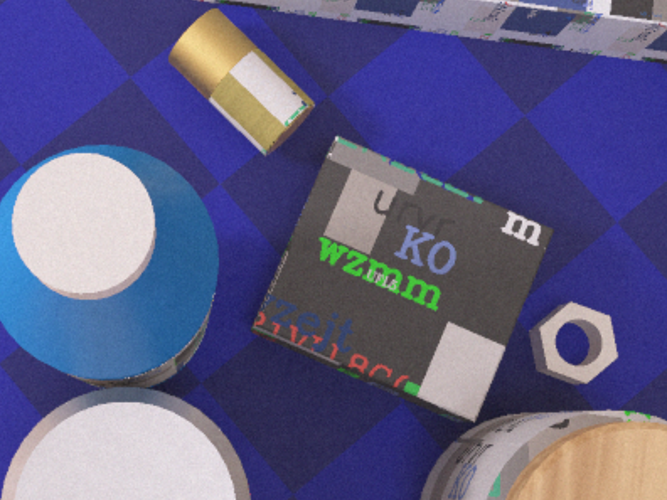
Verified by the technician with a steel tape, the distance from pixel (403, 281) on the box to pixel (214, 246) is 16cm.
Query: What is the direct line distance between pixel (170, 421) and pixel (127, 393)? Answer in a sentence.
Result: I get 1.8cm.
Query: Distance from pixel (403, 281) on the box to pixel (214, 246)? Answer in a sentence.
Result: That's given as 16cm.
